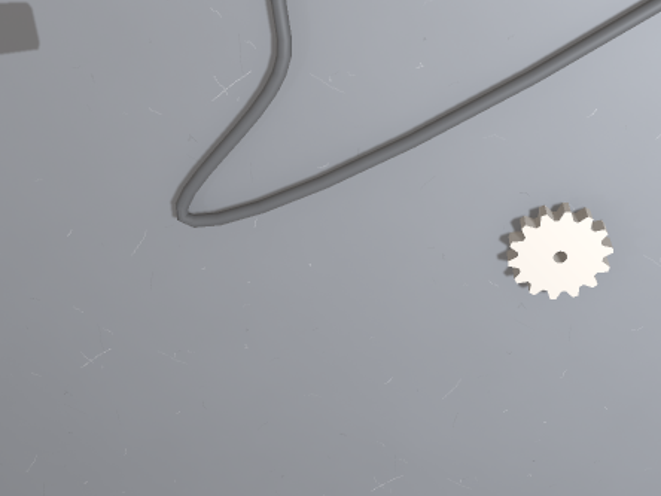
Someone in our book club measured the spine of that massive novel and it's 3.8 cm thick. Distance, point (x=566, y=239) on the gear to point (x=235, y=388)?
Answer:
I'd say 19 cm.
